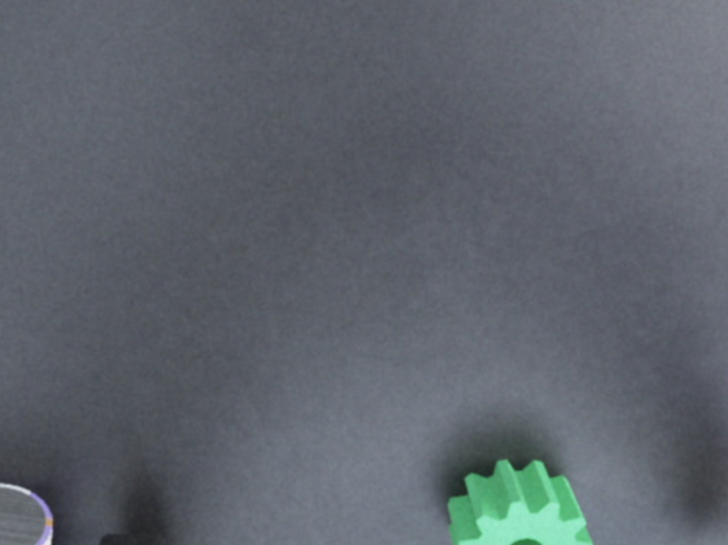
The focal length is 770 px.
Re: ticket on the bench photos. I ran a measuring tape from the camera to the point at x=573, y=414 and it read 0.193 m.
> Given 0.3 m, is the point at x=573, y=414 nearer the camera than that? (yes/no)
yes
